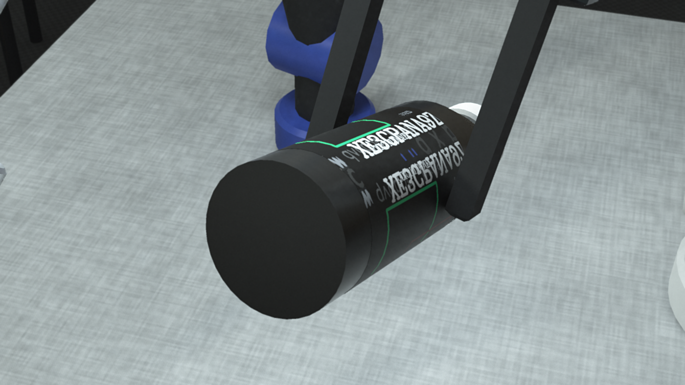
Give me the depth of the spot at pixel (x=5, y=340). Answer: 660 mm.
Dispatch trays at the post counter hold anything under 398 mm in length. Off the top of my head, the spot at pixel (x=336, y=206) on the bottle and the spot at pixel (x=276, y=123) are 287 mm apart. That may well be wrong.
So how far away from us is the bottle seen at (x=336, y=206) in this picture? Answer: 273 mm.
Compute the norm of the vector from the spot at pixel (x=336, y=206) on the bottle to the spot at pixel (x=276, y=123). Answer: 540 mm.
